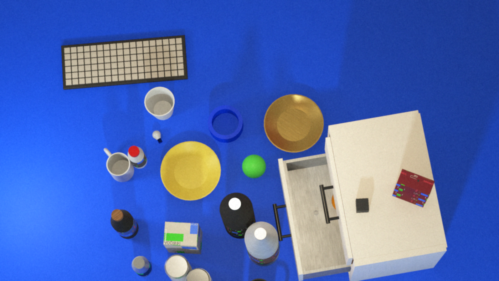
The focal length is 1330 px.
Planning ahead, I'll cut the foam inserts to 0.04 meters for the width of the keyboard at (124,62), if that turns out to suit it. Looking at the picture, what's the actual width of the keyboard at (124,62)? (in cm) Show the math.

Distance ≈ 381.7 cm
Opposite edges: (122, 40), (125, 84)
Span in the image = √((125 - 122)² + (84 - 40)²) = 44 px
Actual span = distance × span in the image / focal length = 381.7 × 44 / 1330 = 12.6 cm
